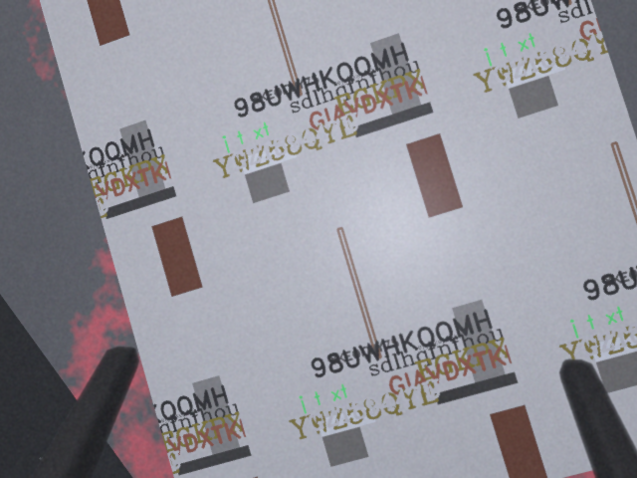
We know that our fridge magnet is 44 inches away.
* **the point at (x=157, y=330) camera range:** 9 inches
